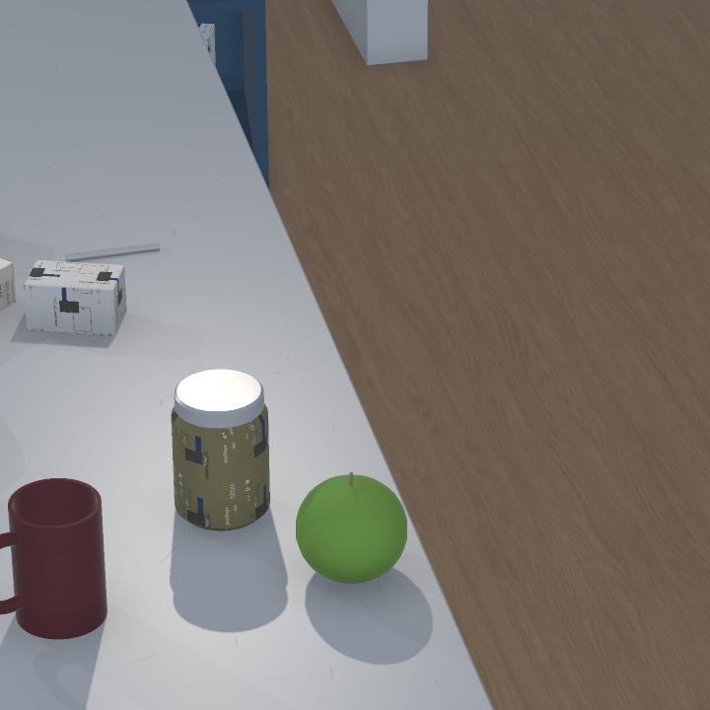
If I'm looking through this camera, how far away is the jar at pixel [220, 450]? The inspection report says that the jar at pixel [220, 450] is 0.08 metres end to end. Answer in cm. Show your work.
True span = 8.0 cm (your figure)
Endpoints: (217, 370), (224, 529)
Span in pixels = sqrt((224 - 217)^2 + (529 - 370)^2) = 159 px
Focal length: about 2900 px
Distance = focal length * true span / span in pixels = 2900 * 8.0 / 159 = 145.9 cm
